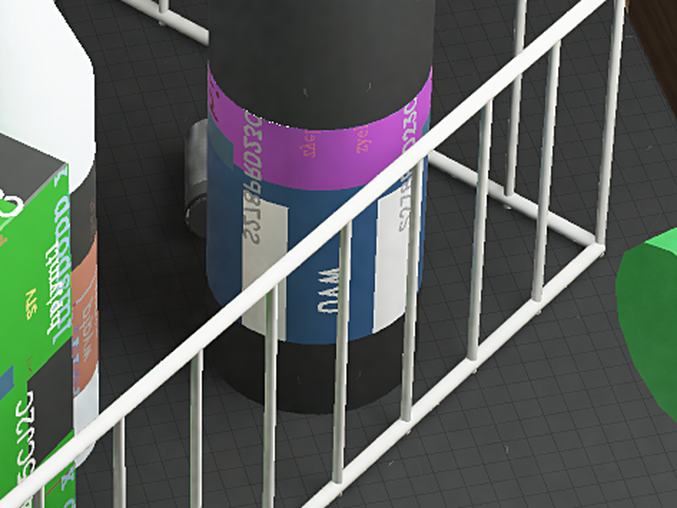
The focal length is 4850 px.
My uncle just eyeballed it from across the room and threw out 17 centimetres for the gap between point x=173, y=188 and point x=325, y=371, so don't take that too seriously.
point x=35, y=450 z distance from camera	184 centimetres
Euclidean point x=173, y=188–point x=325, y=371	15 centimetres
